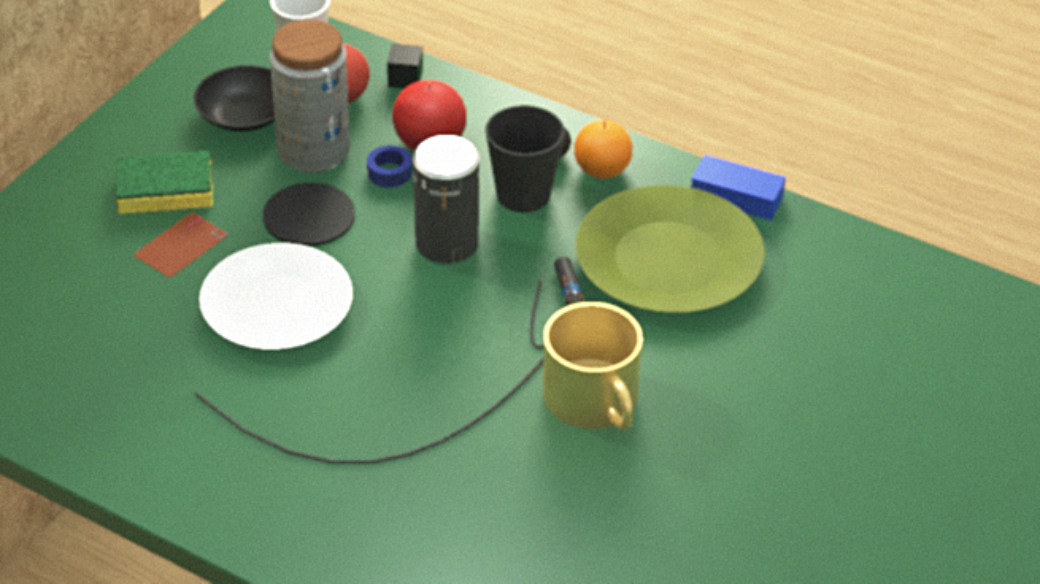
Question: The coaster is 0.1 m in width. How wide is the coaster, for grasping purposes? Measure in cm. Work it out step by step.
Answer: Physical size = 10.0 cm, as given
So the width is 10.0 cm.
